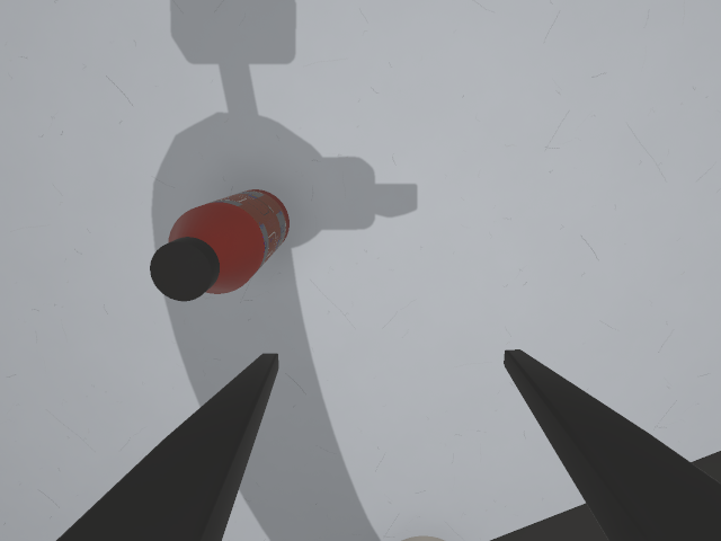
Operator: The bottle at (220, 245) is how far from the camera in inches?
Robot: 9.4
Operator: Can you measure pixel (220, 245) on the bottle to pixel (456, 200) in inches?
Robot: 8.1
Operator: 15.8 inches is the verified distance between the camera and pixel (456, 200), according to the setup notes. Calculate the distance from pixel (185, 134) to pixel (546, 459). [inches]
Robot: 18.7
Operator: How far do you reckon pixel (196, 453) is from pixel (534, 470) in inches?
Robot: 17.9
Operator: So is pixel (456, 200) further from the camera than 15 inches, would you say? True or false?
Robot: True.
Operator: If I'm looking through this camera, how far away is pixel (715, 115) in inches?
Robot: 15
